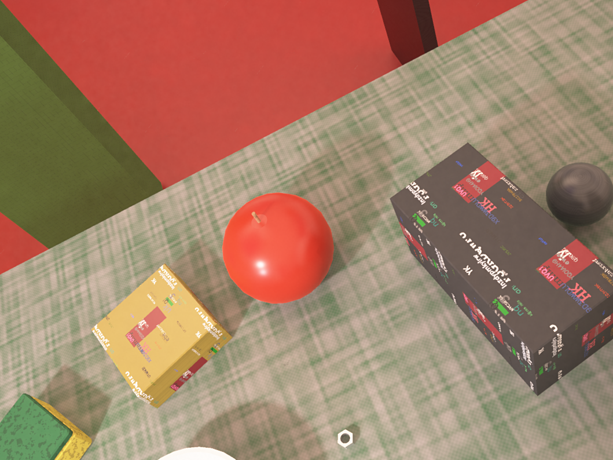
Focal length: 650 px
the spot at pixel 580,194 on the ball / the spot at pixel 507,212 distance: 0.06 m
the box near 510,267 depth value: 0.36 m
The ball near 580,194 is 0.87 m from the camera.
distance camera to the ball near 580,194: 0.87 m
